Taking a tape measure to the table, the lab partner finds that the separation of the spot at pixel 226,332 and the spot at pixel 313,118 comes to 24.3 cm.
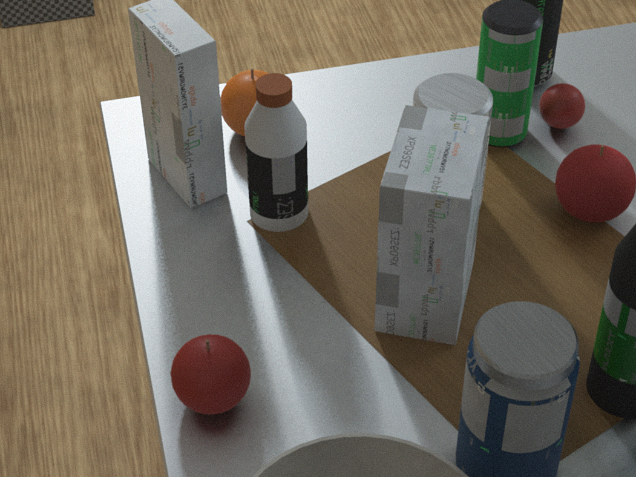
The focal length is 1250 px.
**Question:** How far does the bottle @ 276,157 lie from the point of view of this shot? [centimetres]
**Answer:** It's 88.1 centimeters away.

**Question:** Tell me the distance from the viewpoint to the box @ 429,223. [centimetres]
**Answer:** The depth is 77.7 centimeters.

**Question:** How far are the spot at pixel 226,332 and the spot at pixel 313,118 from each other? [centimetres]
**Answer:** It's 24.3 centimeters, as stated.

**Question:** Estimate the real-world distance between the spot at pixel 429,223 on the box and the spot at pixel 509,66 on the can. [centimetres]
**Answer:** 21.6 centimeters

